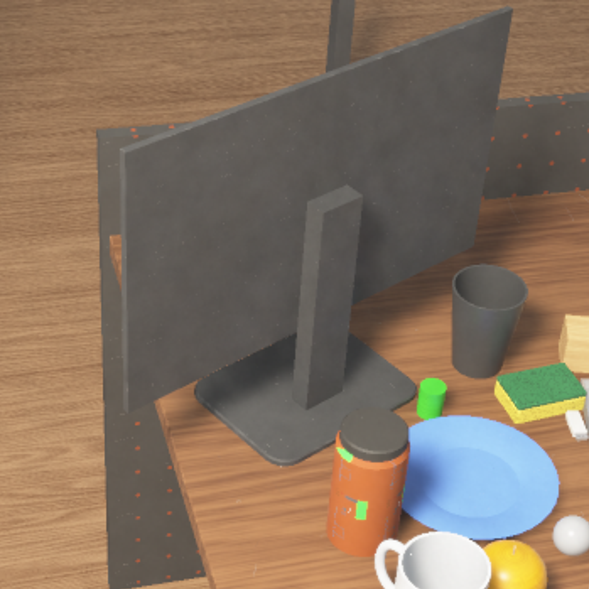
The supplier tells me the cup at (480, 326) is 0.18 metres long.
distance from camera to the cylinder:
2.43 metres
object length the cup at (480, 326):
0.18 metres
